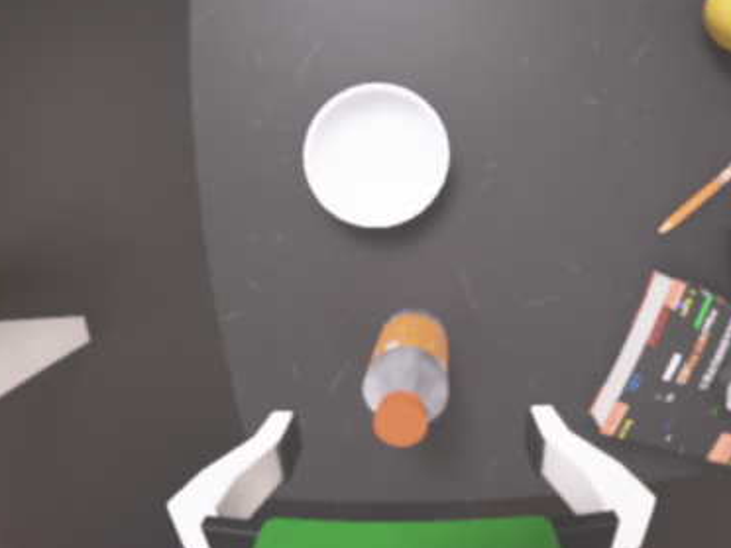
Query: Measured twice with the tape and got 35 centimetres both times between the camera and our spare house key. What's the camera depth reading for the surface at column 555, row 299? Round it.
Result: About 35 centimetres
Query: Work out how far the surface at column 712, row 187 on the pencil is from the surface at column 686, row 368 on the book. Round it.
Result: About 15 centimetres
